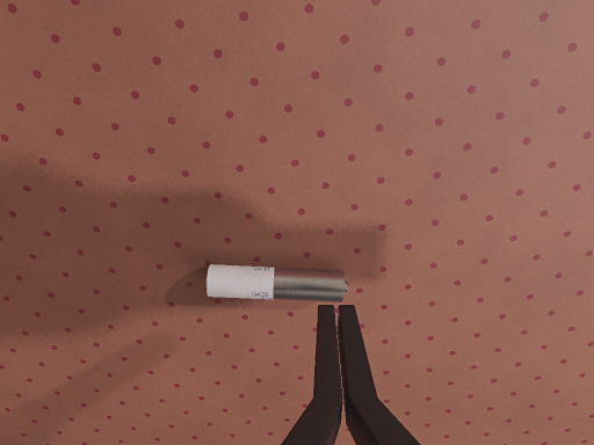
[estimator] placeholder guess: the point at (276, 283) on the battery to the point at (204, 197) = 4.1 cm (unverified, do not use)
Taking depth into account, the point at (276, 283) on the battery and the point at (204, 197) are 3.5 cm apart.
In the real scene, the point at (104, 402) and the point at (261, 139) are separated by 13.3 cm, point to point.
